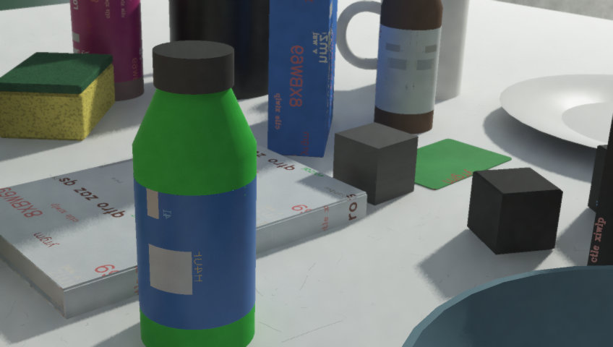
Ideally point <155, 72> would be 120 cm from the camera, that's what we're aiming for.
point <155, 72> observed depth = 31 cm
